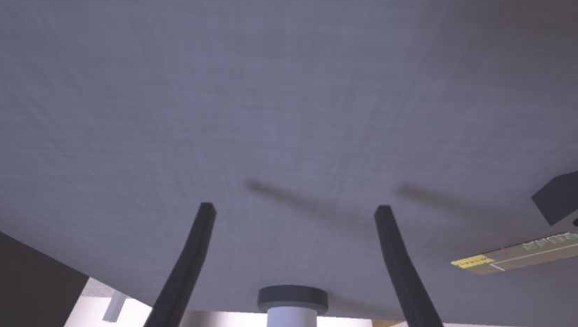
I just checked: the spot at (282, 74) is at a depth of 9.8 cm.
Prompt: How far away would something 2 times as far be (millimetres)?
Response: 196 millimetres

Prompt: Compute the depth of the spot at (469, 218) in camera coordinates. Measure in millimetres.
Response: About 180 millimetres

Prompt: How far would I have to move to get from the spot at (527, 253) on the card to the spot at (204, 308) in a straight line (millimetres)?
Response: About 533 millimetres

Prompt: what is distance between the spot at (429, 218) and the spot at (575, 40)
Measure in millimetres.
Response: About 129 millimetres

